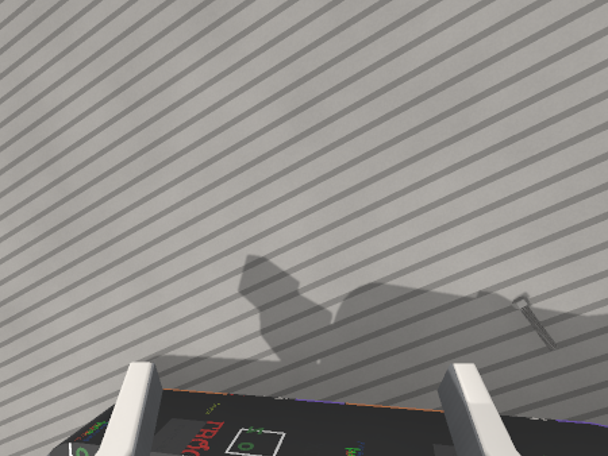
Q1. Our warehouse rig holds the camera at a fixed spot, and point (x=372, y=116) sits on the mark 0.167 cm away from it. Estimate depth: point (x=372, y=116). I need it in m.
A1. About 0.167 m, going by the photo. Is 0.167 cm a typo?

